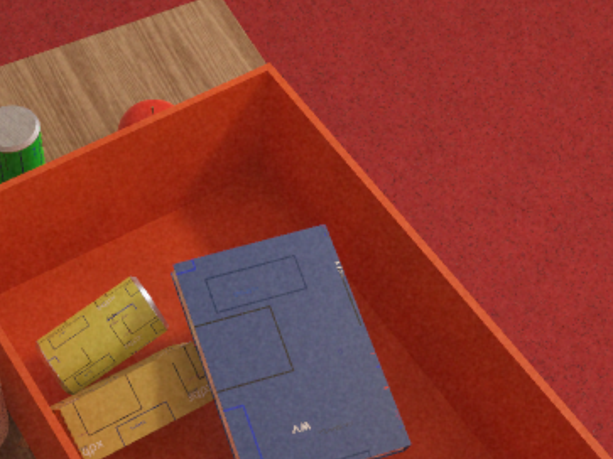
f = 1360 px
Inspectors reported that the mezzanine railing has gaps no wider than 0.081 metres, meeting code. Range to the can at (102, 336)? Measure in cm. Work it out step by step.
True size ≈ 6.3 cm
Opposite edges: (82, 309), (119, 361)
Size in pixels = √((119 − 82)² + (361 − 309)²) = 64 px
Depth = focal length × true size / size in pixels = 1360 × 6.3 / 64 = 133.9 cm
